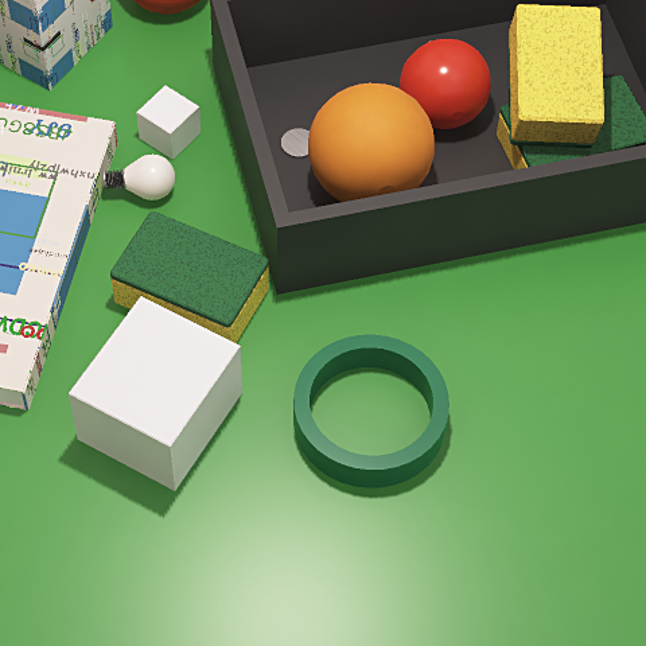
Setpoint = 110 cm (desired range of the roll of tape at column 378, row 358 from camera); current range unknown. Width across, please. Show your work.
Depth ≈ 104.7 cm
Opposite edges: (294, 411), (447, 411)
Size in pixels = 447 − 294 = 153 px
Focal length ≈ 1720 px
True size = depth × size in pixels ÷ focal length = 104.7 × 153 ÷ 1720 = 9.3 cm
